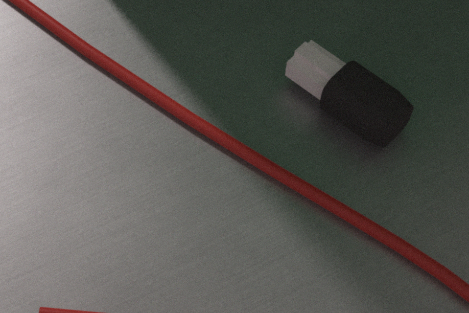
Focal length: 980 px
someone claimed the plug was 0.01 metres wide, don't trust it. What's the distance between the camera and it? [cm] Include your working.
Actual size ≈ 1.7 cm
Edge pixels: (330, 116), (364, 67)
Size in pixels = sqrt((364 - 330)^2 + (116 - 67)^2) = 60 px
Distance from the camera = focal length * actual size / size in pixels = 980 * 1.7 / 60 = 27.8 cm
